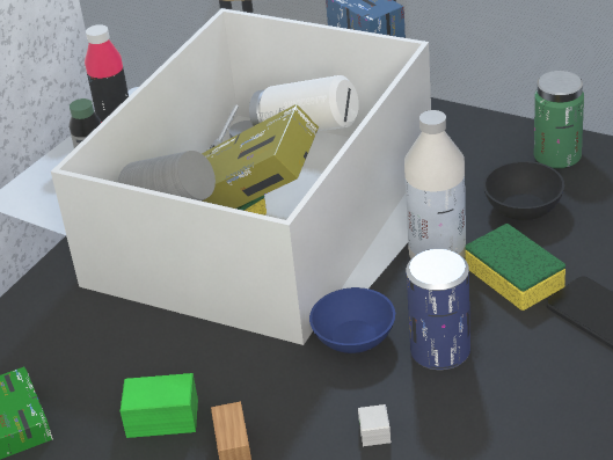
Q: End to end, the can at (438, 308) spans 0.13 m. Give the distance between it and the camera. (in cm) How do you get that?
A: Real size = 13.0 cm (as stated)
Endpoints: (436, 249), (439, 368)
Size in pixels = √((439 - 436)² + (368 - 249)²) = 119 px
Focal length ≈ 1300 px
Distance from the camera = focal length × real size / size in pixels = 1300 × 13.0 / 119 = 142.0 cm
